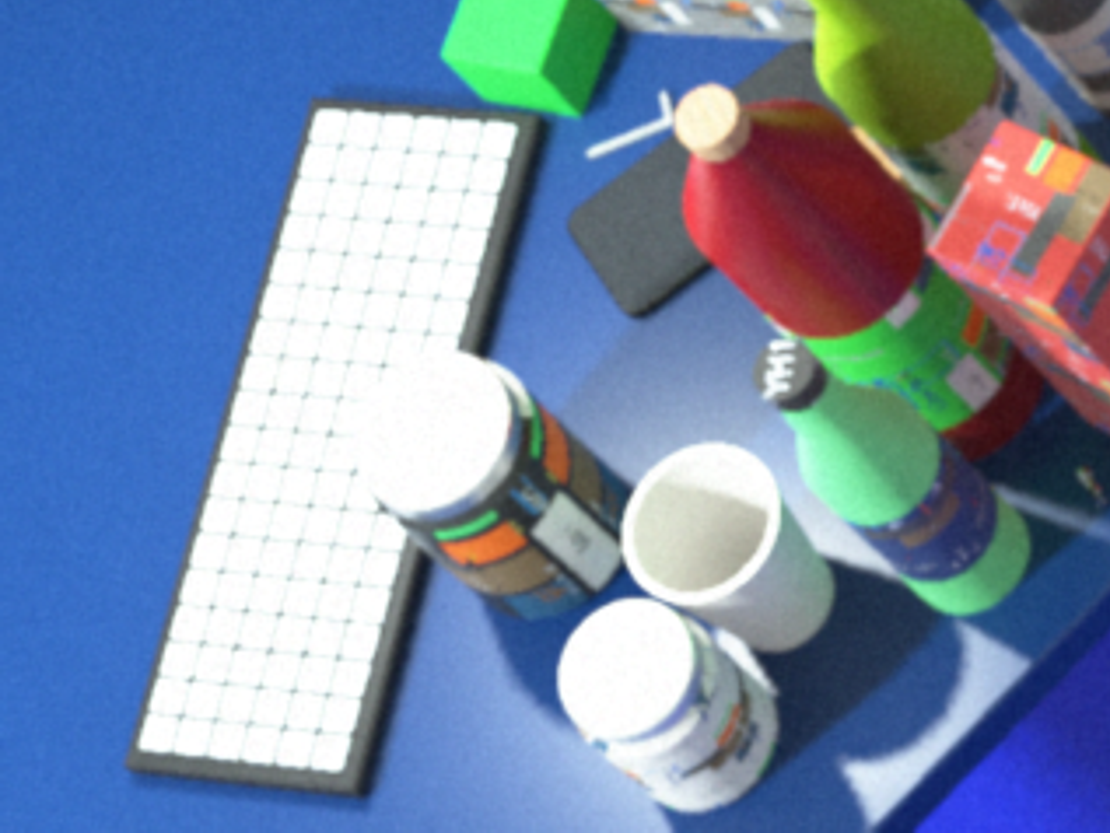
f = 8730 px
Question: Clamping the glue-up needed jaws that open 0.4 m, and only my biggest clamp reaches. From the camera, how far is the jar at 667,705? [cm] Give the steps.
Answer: True span ≈ 7.3 cm
Endpoints: (613, 762), (719, 646)
Apparent span = √((719 - 613)² + (762 - 646)²) = 157 px
Depth = focal length × true span / apparent span = 8730 × 7.3 / 157 = 405.9 cm
